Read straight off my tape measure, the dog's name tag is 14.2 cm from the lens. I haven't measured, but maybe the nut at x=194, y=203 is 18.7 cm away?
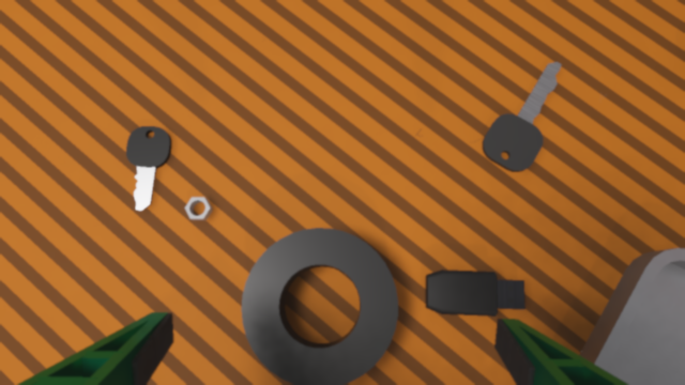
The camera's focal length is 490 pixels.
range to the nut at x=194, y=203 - 21.7 cm.
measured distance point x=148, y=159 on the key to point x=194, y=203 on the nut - 3 cm.
